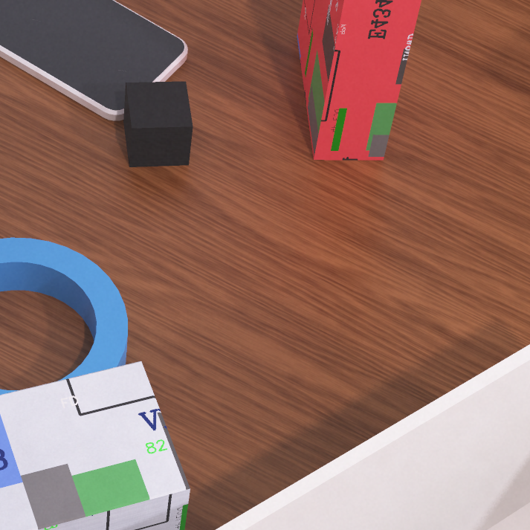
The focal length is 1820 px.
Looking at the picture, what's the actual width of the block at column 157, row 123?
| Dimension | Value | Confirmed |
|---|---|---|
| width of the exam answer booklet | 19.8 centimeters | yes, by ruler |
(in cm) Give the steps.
Depth ≈ 96.4 cm
Edges: (124, 125), (192, 122)
Span in pixels = √((192 - 124)² + (125 - 122)²) = 68 px
True span = depth · span in pixels / focal length = 96.4 · 68 / 1820 = 3.6 cm
